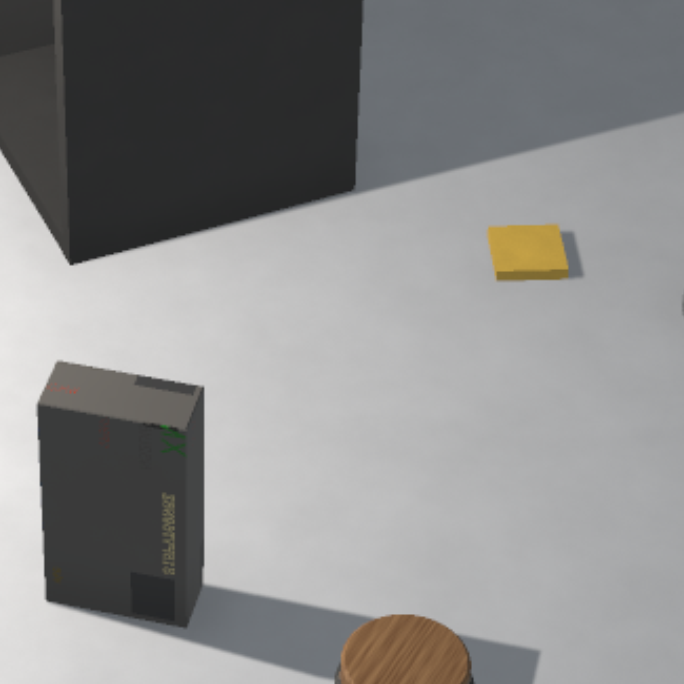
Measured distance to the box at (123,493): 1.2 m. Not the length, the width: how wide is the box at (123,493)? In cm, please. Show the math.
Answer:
Distance = 120.0 cm (as stated)
Edges: (41, 494), (203, 494)
Apparent size = 203 − 41 = 162 px
Focal length ≈ 2800 px
Real size = distance × apparent size ÷ focal length = 120.0 × 162 ÷ 2800 = 6.9 cm
